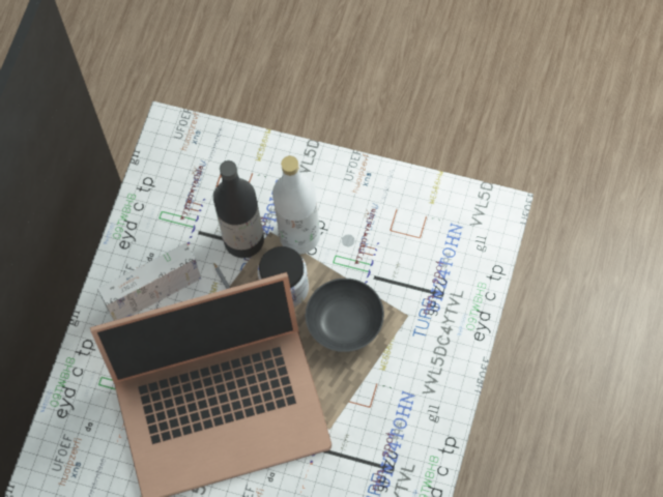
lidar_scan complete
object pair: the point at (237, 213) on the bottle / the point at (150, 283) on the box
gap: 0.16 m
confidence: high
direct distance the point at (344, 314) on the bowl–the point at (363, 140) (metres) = 0.71
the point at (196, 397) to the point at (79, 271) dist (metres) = 0.51
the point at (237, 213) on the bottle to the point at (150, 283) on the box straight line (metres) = 0.16
